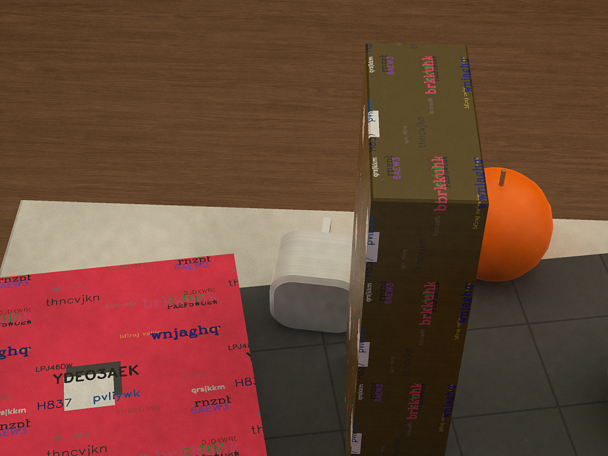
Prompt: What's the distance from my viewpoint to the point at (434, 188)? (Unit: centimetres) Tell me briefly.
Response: 39 cm.

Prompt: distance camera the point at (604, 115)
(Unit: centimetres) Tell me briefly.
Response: About 210 cm.

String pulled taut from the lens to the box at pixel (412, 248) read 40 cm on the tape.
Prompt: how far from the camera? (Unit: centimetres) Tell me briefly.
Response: The depth is 40 cm.

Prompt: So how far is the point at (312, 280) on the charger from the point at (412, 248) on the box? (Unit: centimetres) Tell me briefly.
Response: Straight line: 17 cm.

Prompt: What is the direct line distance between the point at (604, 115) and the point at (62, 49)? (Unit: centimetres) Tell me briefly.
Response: It comes to 101 cm.

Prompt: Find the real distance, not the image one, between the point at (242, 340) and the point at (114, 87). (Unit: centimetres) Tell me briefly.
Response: 163 cm

